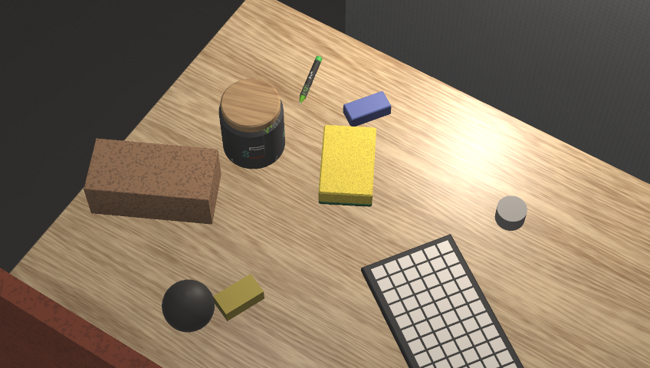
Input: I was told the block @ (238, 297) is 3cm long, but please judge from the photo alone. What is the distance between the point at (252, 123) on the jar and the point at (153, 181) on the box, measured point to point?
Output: Estimated: 15cm.
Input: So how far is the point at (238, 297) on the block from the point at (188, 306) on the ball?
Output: My estimate is 8cm.
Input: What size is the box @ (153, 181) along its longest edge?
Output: 17cm.
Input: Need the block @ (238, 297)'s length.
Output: Approximately 6cm.
